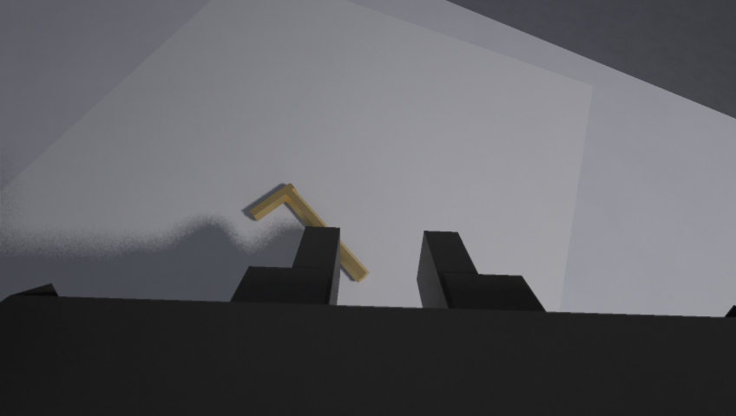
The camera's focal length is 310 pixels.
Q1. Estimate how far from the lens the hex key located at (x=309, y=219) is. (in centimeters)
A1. 17.3

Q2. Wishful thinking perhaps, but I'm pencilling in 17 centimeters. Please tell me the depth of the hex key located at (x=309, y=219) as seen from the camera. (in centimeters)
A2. 17.3

